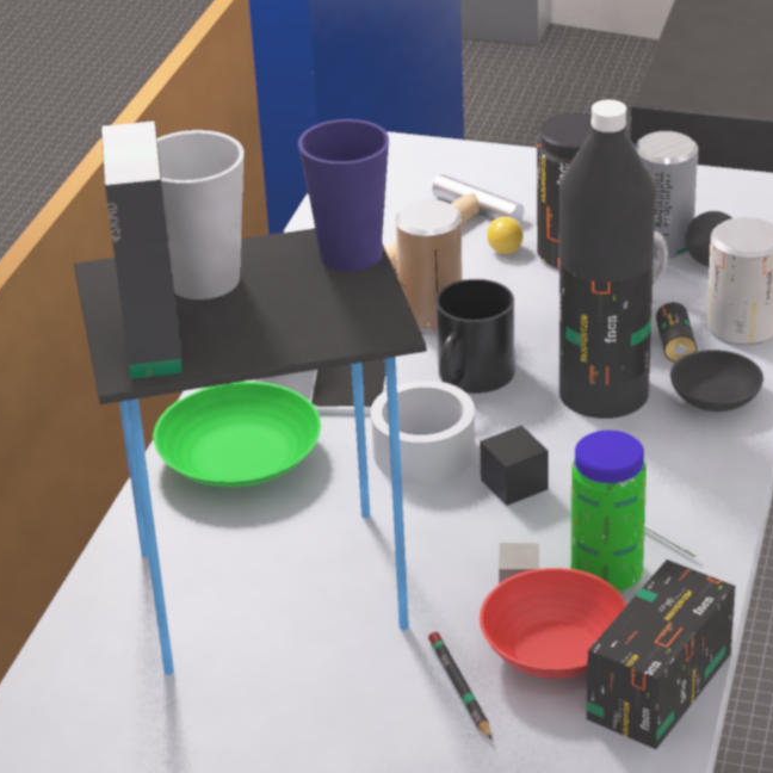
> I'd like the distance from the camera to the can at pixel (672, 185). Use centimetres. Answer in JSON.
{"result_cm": 219}
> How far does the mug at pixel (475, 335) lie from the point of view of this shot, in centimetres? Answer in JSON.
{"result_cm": 201}
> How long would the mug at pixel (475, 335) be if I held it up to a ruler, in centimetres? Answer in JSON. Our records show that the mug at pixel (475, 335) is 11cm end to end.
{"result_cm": 11}
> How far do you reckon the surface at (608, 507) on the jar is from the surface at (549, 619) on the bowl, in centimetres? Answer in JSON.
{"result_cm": 11}
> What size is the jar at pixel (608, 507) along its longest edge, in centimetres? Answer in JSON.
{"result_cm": 13}
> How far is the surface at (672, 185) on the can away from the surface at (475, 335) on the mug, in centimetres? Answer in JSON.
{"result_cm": 30}
